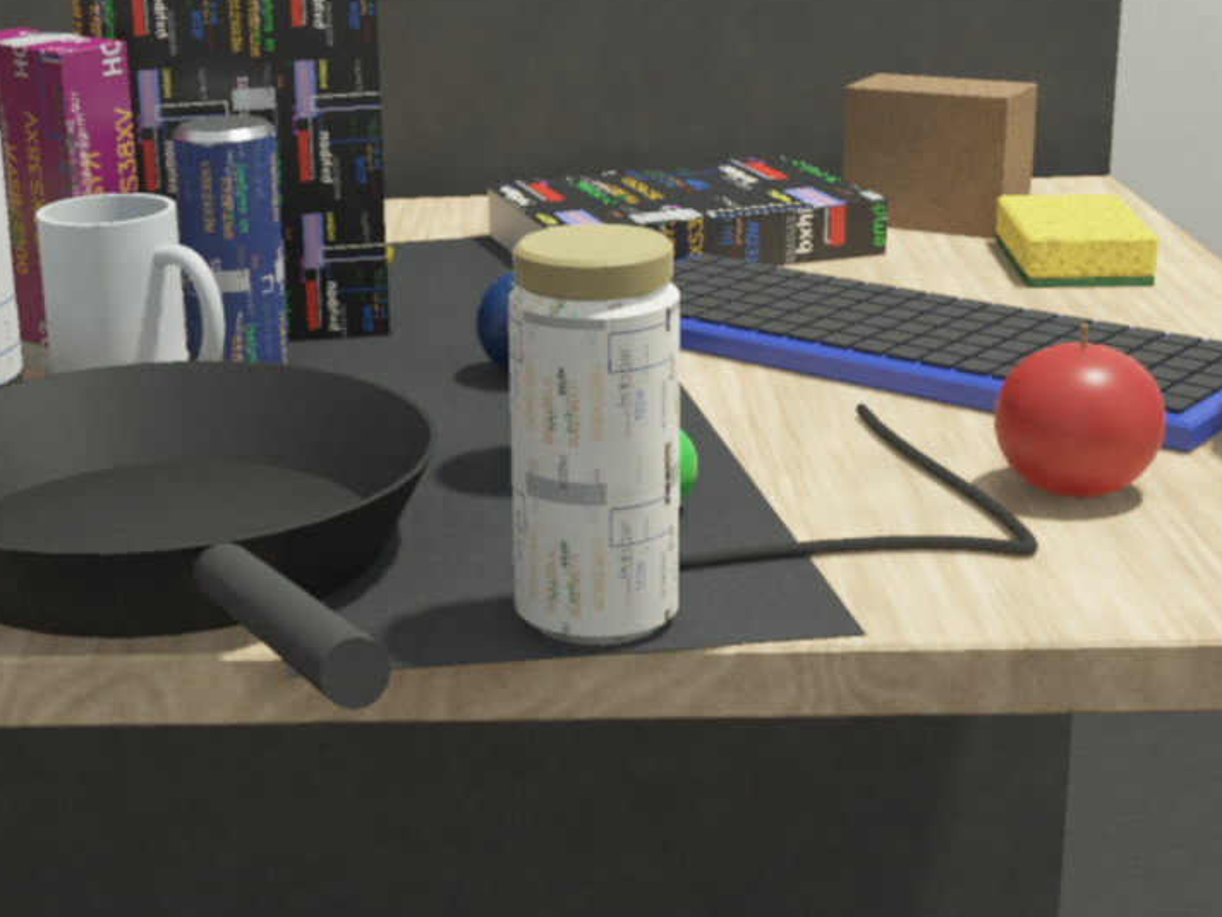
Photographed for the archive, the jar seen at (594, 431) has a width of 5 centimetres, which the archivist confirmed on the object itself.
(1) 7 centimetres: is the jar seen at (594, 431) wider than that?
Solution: No.
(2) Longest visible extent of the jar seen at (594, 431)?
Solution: 12.9 centimetres.
